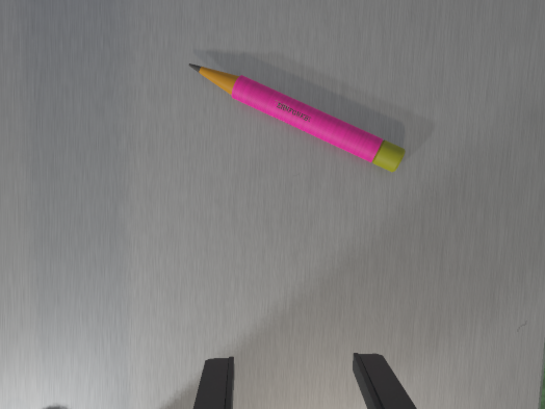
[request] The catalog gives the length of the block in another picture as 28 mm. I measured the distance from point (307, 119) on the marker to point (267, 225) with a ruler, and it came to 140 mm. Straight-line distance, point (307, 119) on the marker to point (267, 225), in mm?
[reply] From what you told me, 140 mm.
